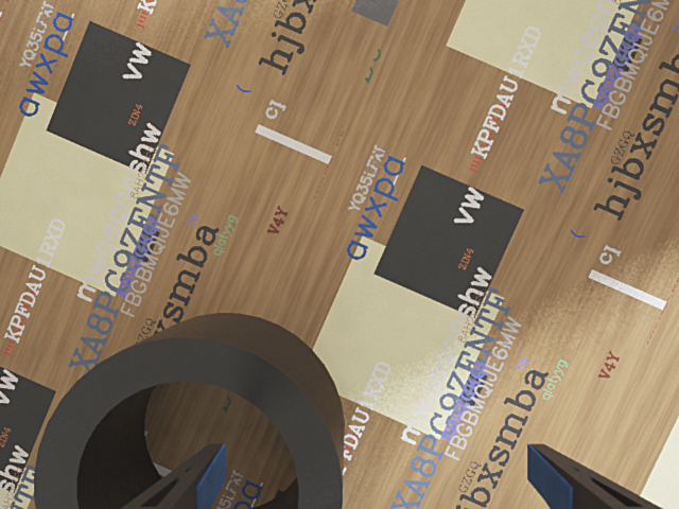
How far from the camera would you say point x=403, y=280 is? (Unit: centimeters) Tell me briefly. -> Depth: 18.8cm.
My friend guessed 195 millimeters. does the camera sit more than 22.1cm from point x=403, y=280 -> No
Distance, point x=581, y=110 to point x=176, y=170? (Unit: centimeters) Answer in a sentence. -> It's about 17.8cm.
